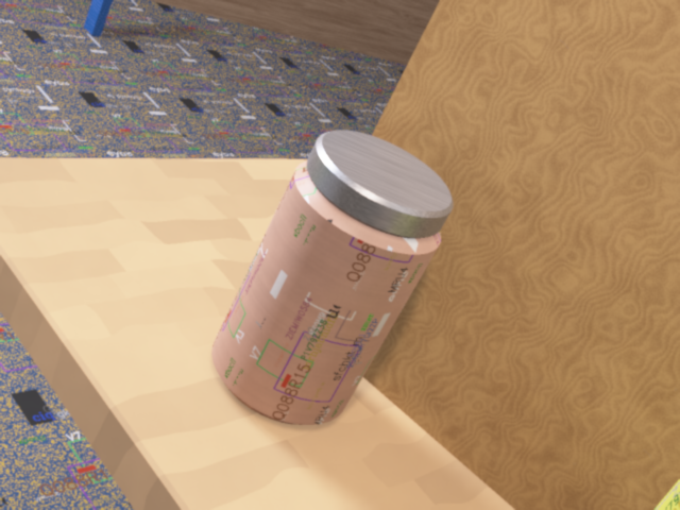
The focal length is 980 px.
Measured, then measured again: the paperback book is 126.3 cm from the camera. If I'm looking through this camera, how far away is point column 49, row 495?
146.1 cm.
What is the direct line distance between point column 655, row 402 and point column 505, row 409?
7.7 cm.
